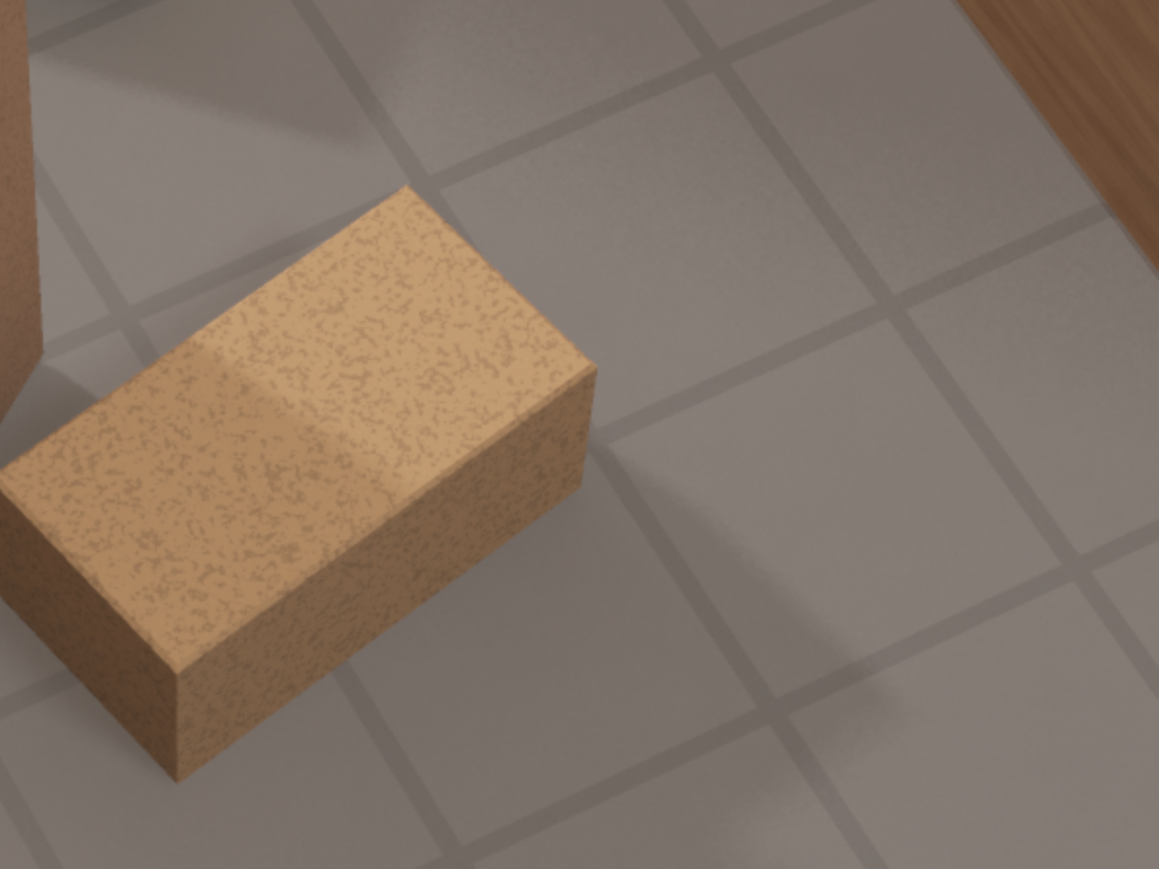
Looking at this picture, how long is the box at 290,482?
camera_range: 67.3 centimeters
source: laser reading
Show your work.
Depth ≈ 67.3 cm (your figure)
Edges: (54, 652), (530, 302)
Size in pixels = sqrt((530 - 54)^2 + (652 - 302)^2) = 591 px
Focal length ≈ 4620 px
Physical size = depth * size in pixels / focal length = 67.3 * 591 / 4620 = 8.6 cm
